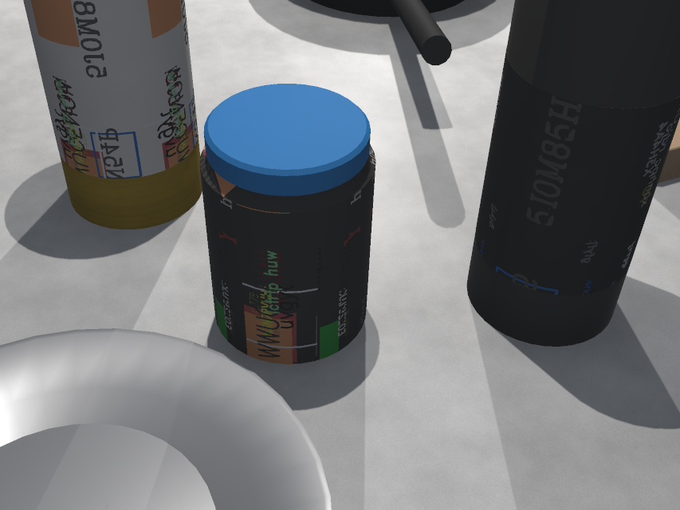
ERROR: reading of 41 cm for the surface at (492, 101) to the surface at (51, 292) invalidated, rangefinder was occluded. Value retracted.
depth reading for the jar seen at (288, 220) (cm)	38.5
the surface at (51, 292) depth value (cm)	49.6
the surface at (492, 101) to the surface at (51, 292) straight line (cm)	36.9
